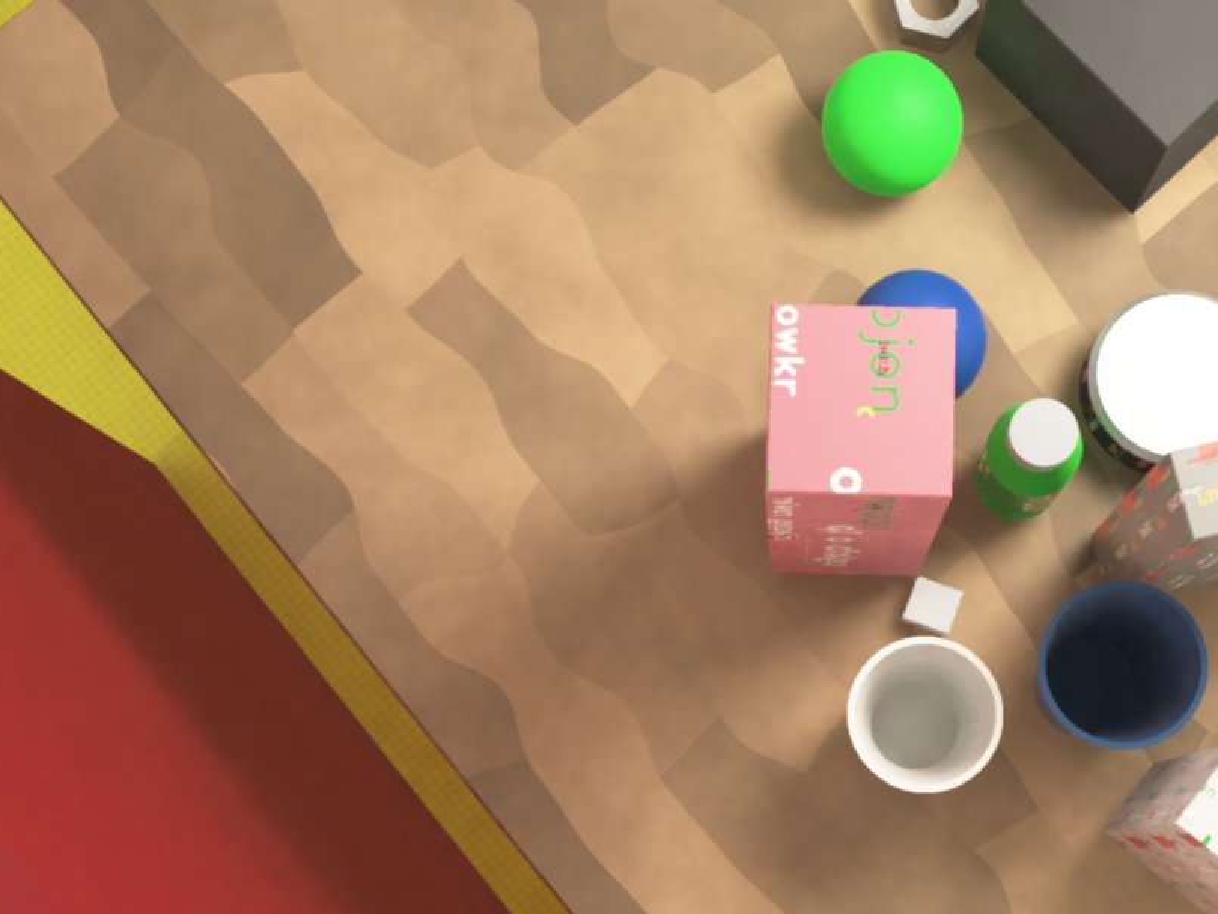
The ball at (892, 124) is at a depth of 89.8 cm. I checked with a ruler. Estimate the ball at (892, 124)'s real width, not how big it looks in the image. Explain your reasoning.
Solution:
Depth = 89.8 cm (given)
Edge pixels: (822, 123), (961, 123)
Apparent span = 961 − 822 = 139 px
Focal length ≈ 1930 px
Actual span = depth × apparent span / focal length = 89.8 × 139 / 1930 = 6.5 cm
